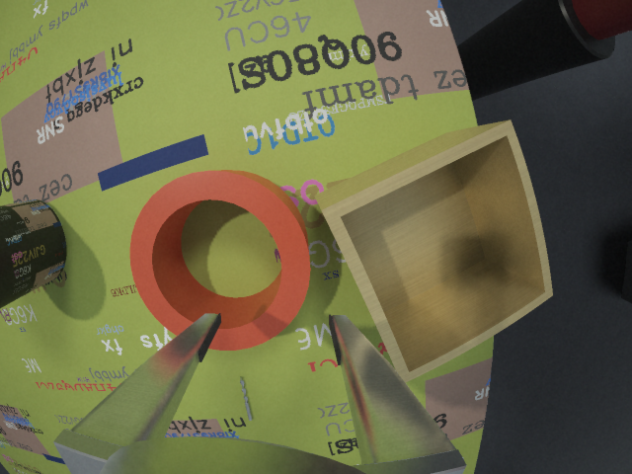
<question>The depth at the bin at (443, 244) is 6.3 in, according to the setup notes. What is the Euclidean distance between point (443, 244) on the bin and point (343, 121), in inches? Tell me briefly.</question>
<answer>Straight line: 3.2 in.</answer>
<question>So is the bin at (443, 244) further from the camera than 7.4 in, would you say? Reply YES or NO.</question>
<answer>NO.</answer>
